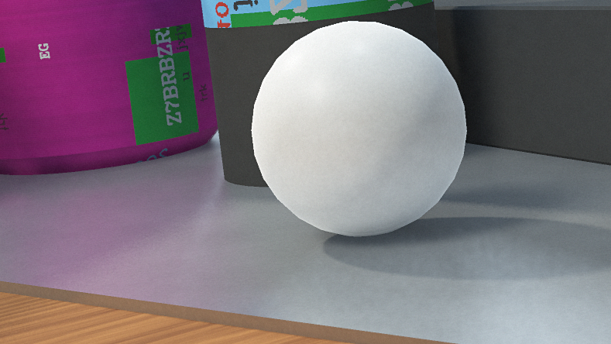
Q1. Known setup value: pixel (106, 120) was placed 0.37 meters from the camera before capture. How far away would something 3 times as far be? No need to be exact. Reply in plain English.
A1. Going by the figure you gave, it's 1.11 meters.

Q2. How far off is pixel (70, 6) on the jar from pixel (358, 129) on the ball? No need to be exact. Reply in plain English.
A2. It comes to 0.15 meters.

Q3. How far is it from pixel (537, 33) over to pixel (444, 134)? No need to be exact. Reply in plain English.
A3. 0.08 meters

